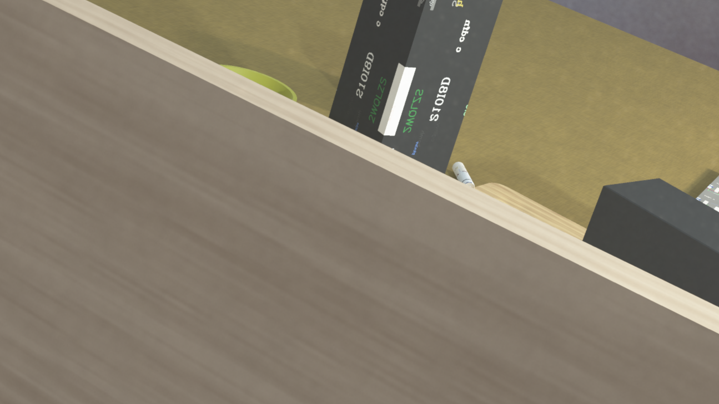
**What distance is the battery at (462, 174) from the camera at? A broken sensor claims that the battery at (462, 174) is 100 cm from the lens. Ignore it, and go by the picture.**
120.2 cm.

